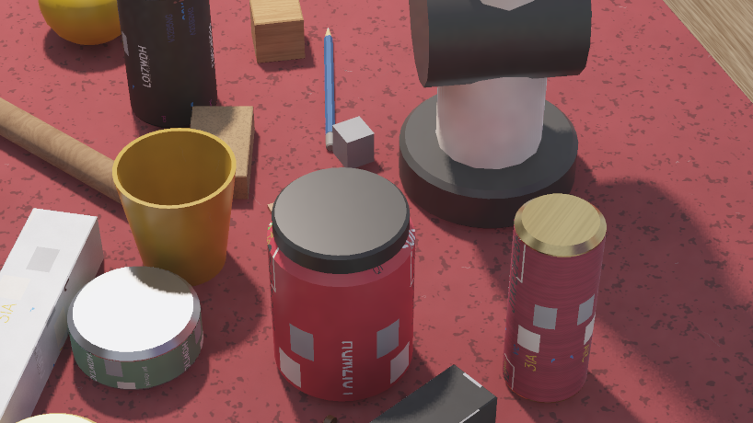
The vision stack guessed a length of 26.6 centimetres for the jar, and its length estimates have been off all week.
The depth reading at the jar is 94.8 centimetres.
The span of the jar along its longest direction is 14.5 centimetres.
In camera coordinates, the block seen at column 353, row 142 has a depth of 116.9 centimetres.
